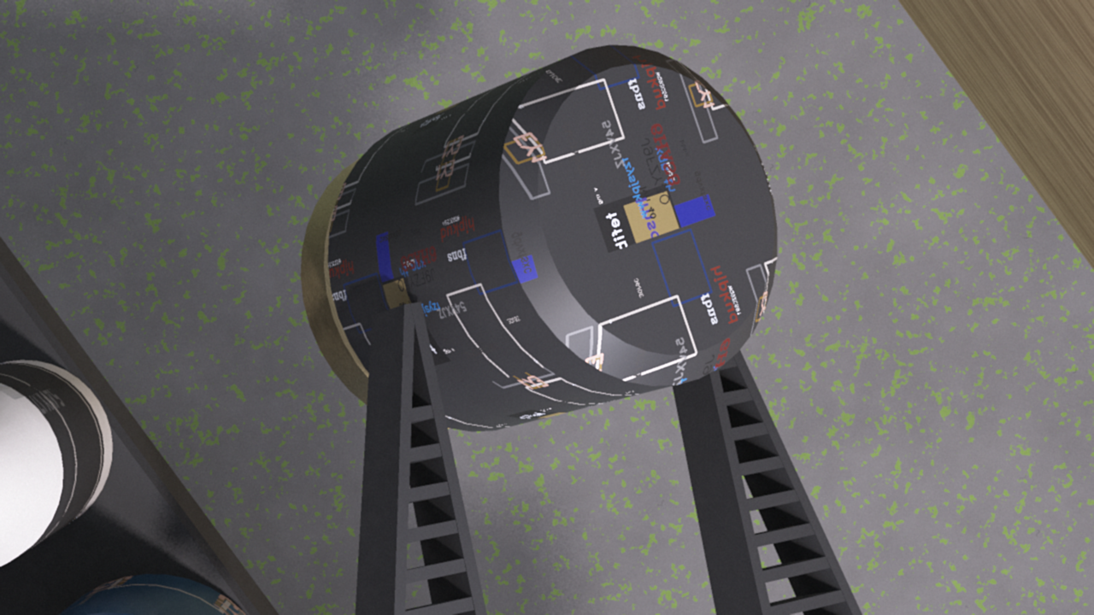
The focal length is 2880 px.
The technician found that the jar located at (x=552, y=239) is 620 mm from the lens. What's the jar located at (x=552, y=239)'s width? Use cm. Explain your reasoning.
Distance from the camera ≈ 62.0 cm (as stated)
Opposite edges: (495, 87), (580, 408)
Apparent span = √((580 − 495)² + (408 − 87)²) = 332 px
Actual span = distance from the camera × apparent span / focal length = 62.0 × 332 / 2880 = 7.1 cm
